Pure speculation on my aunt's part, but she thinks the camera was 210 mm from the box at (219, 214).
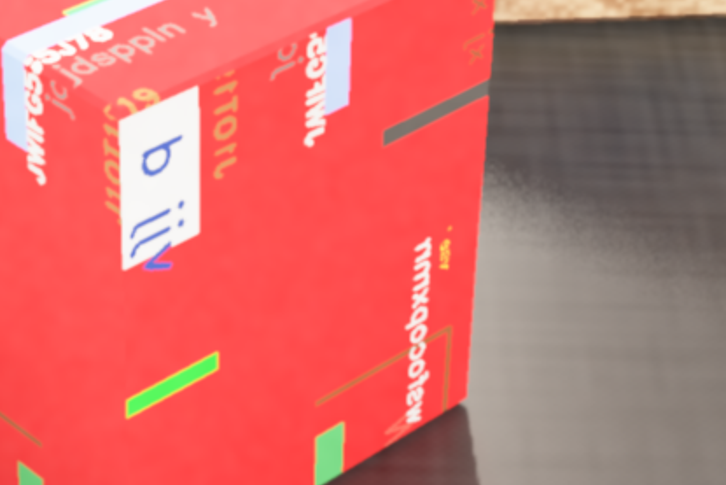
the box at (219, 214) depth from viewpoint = 293 mm
